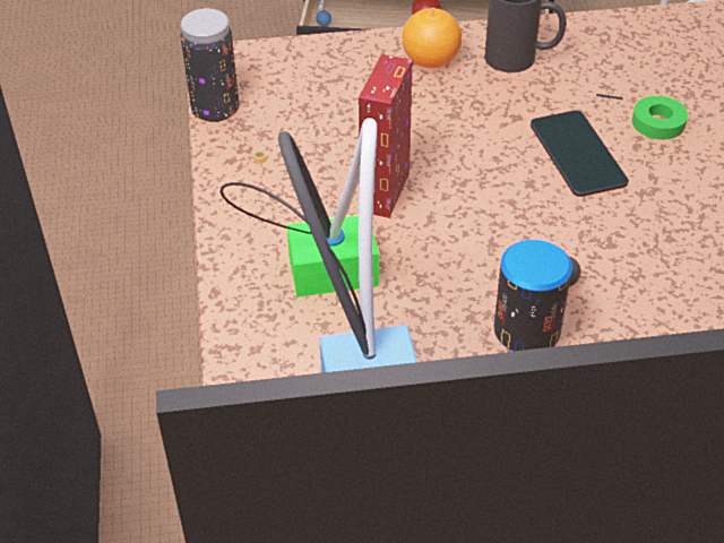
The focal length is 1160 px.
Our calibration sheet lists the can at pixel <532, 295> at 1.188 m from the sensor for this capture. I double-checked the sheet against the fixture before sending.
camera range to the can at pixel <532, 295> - 1.188 m
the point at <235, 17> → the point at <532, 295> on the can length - 2.315 m
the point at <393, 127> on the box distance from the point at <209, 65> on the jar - 0.289 m
